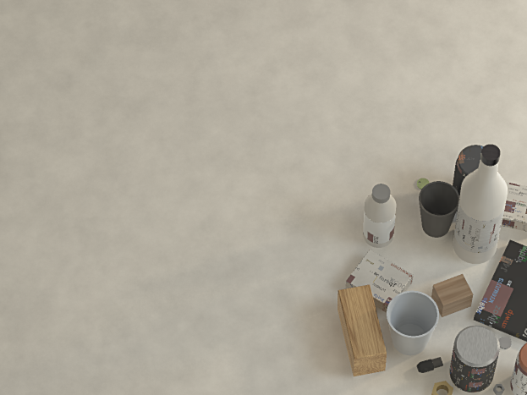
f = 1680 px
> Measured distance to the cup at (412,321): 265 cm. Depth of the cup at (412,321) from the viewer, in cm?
265 cm.
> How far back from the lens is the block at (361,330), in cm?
257 cm.
